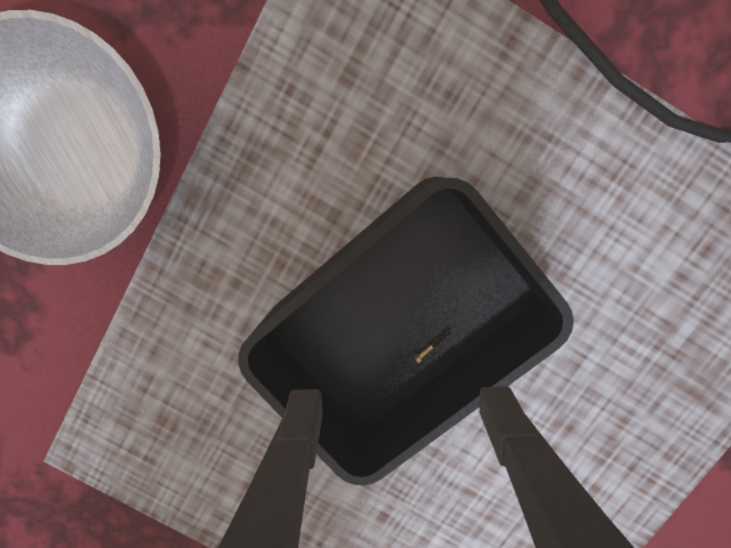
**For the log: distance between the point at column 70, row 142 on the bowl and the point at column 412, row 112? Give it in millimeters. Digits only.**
172

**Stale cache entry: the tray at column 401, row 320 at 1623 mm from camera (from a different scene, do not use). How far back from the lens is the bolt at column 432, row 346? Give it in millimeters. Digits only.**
251

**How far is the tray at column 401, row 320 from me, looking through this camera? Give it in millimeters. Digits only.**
252

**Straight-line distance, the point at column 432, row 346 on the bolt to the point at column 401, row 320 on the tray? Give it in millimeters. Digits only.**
21

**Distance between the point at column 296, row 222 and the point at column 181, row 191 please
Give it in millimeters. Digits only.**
62

